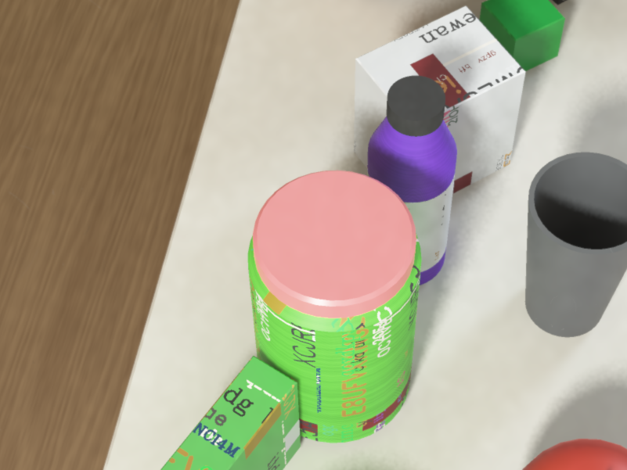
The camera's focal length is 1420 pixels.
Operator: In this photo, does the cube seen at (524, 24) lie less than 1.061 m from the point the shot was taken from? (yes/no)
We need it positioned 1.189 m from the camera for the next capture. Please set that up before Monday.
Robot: yes
